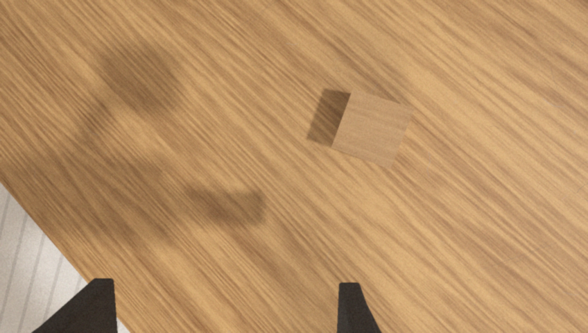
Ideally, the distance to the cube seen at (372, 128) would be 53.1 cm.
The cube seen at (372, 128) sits 17.8 cm from the camera.
